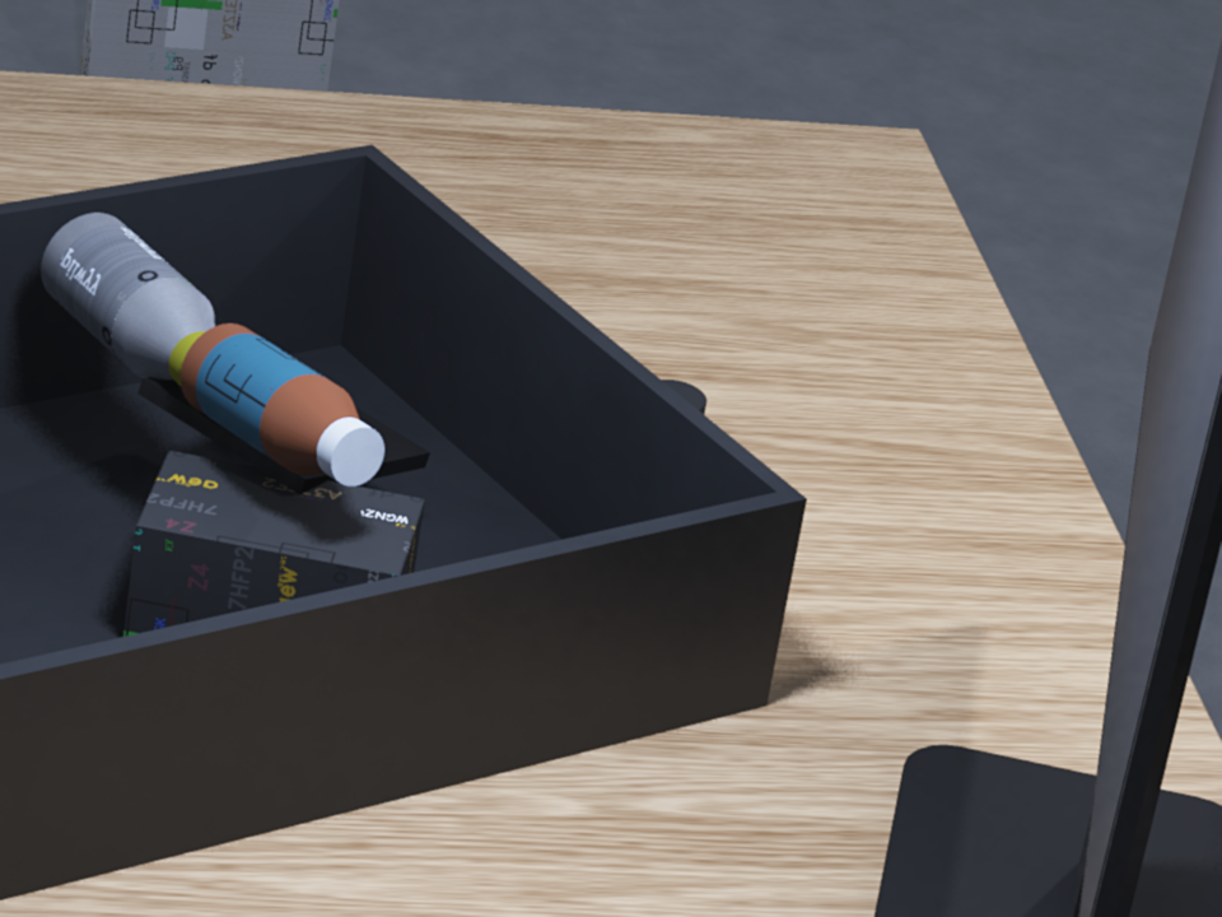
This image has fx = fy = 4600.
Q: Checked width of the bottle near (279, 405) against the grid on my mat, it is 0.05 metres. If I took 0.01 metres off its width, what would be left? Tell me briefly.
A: It works out to 0.04 metres.
